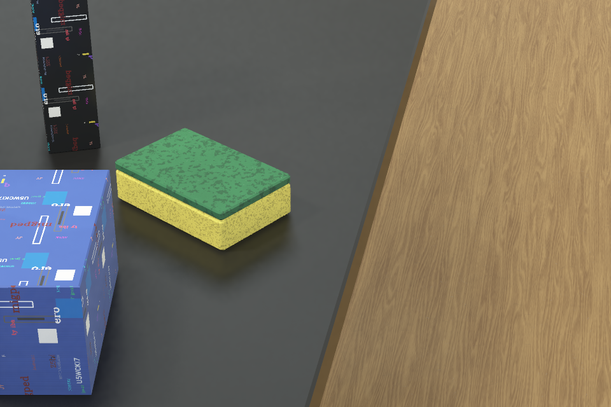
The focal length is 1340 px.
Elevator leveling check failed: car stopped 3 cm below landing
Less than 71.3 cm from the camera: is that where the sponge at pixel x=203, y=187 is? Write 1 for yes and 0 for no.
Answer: 0
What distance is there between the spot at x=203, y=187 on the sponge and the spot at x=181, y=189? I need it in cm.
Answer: ~1.4 cm
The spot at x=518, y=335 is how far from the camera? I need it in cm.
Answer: ~185.2 cm
